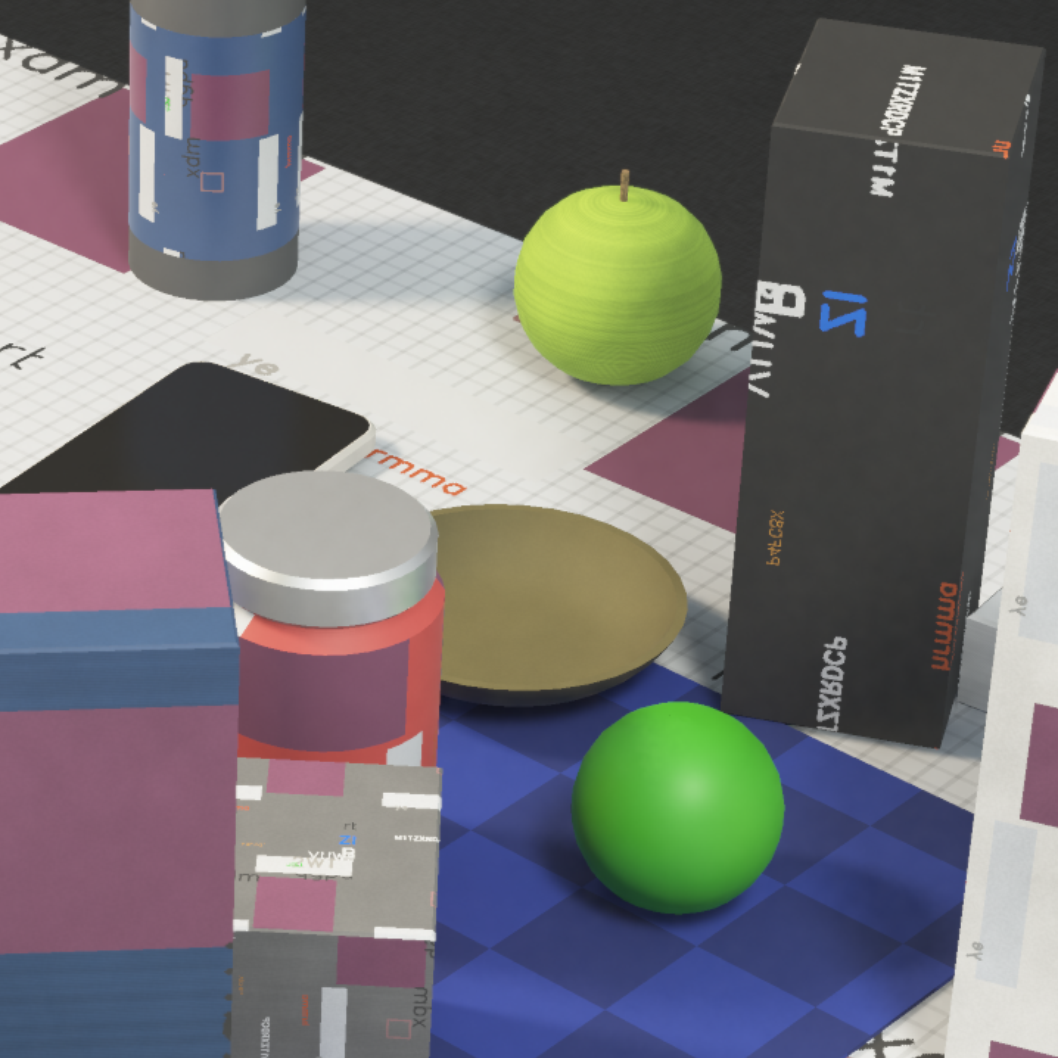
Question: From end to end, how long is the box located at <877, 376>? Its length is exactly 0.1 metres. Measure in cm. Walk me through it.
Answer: Physical size ≈ 10.0 cm (given)
Answer: 10.0 cm
